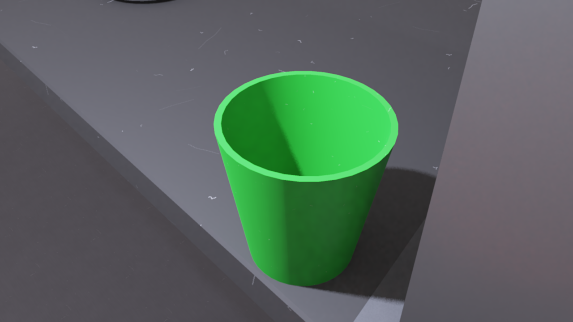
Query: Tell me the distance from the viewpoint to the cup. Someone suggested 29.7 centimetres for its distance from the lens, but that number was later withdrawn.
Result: 28.3 centimetres
